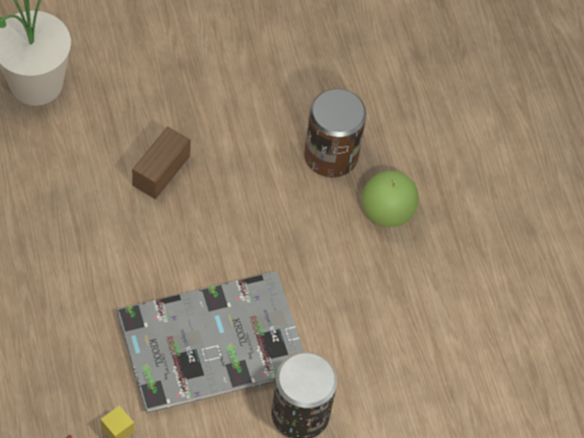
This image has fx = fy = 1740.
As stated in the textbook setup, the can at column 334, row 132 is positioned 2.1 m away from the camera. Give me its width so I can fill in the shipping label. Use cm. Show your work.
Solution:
Distance ≈ 210.0 cm (from the question)
Endpoints: (308, 128), (362, 138)
Apparent size = √((362 − 308)² + (138 − 128)²) = 55 px
Physical size = distance × apparent size / focal length = 210.0 × 55 / 1740 = 6.6 cm
